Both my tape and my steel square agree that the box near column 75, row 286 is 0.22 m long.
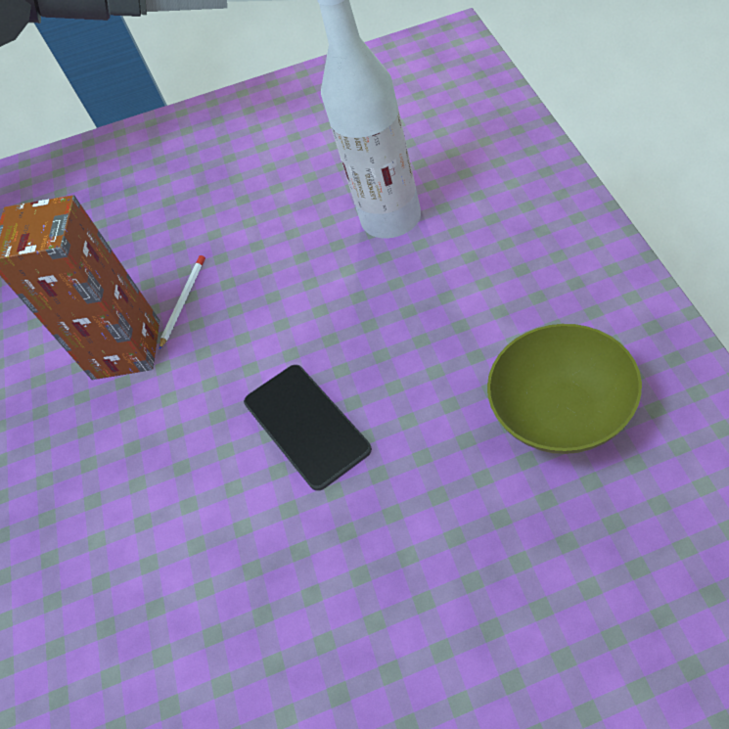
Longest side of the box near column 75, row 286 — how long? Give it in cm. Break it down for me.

Actual size ≈ 22.0 cm (given)
There's nothing to calculate: the length is 22.0 cm.
